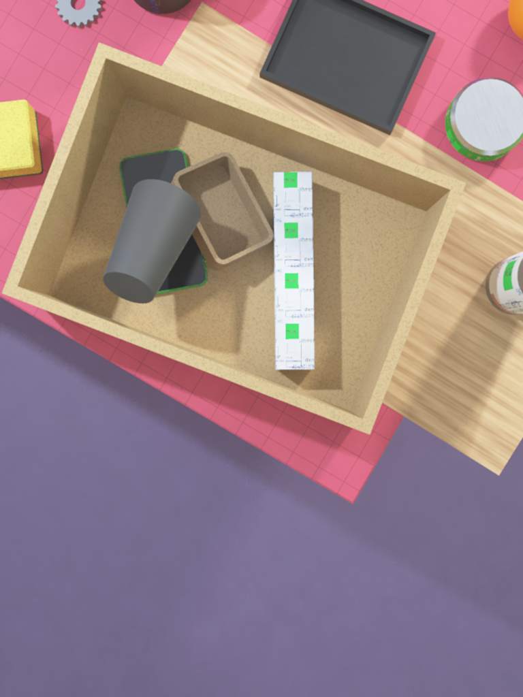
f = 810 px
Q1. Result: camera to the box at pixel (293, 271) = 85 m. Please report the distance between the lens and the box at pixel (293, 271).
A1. It looks closer to 85.3 cm, so I'd double-check that 85 m.

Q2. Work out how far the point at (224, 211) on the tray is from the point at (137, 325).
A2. approximately 15.9 cm

